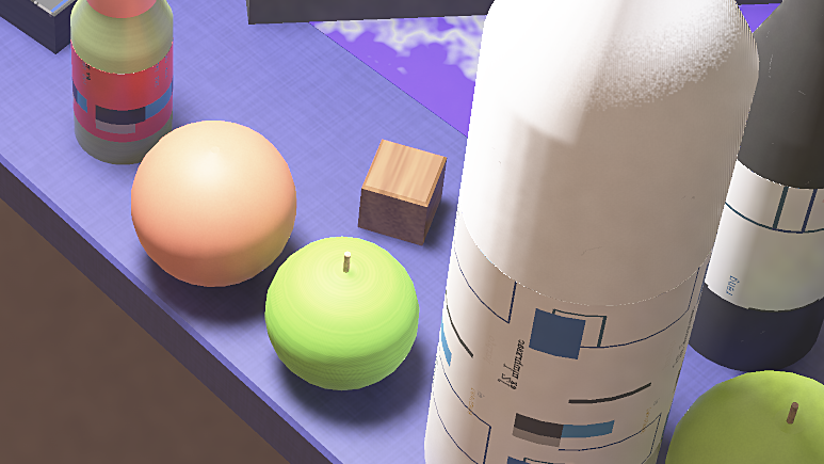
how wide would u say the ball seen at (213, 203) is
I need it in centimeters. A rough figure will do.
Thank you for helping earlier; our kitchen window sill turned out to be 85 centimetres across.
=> 7 centimetres
